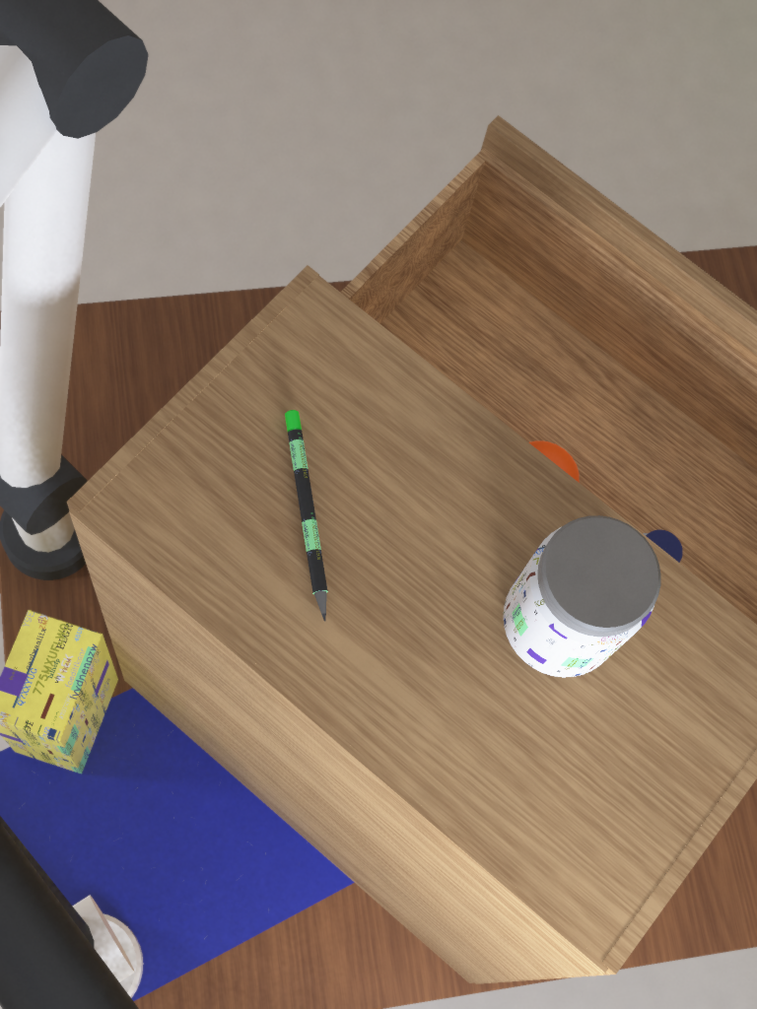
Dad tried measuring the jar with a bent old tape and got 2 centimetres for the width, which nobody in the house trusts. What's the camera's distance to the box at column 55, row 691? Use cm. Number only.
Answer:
113.5
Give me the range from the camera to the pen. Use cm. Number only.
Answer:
87.1
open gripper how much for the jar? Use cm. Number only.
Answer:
7.1
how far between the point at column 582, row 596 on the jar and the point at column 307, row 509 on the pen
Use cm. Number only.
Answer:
19.7
